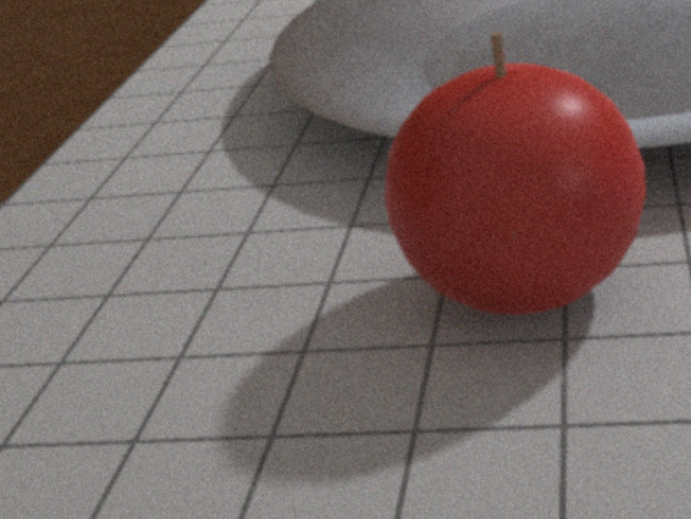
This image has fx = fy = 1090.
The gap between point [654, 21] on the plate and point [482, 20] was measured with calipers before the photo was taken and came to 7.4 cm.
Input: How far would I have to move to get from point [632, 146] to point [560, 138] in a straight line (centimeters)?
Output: 2.2 cm.
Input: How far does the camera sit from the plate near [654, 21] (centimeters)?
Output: 41.5 cm.
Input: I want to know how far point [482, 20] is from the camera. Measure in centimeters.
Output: 45.2 cm.
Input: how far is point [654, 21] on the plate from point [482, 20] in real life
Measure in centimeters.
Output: 7.4 cm.
